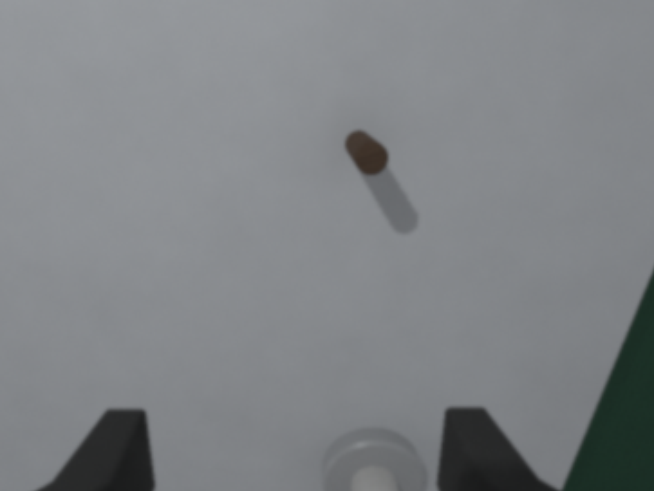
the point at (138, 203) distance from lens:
357 millimetres
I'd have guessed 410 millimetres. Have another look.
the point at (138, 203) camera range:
357 millimetres
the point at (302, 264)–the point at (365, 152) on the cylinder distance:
127 millimetres
